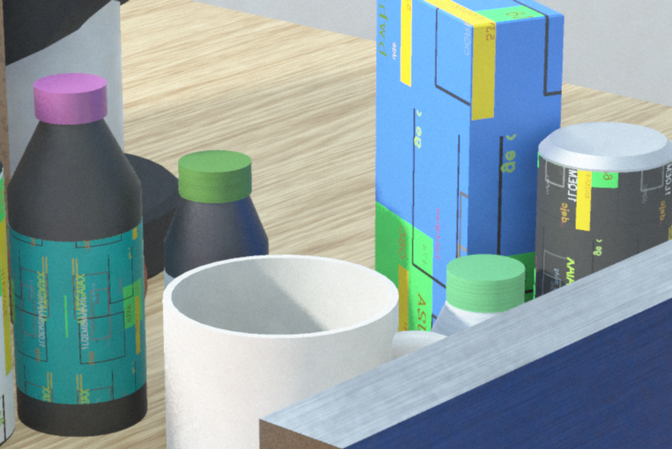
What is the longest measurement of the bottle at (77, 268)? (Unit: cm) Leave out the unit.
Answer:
15.1
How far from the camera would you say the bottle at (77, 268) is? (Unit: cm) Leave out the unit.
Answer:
106
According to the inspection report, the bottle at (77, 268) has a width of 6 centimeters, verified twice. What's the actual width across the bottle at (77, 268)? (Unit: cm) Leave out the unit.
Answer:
6
